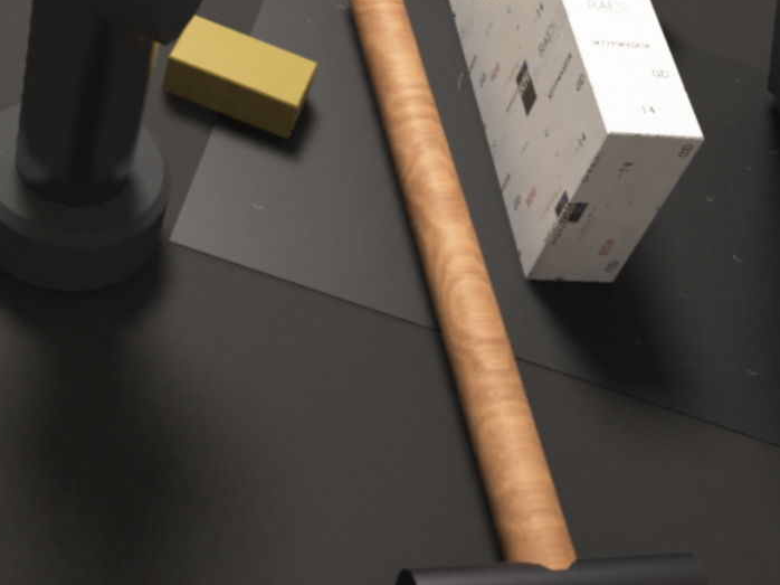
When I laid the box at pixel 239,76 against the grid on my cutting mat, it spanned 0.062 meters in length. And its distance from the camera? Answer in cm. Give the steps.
Physical size ≈ 6.2 cm (from the question)
Endpoints: (173, 50), (304, 101)
Size in the image = √((304 − 173)² + (101 − 50)²) = 141 px
Focal length ≈ 1480 px
Distance from the camera = focal length × physical size / size in the image = 1480 × 6.2 / 141 = 65.1 cm
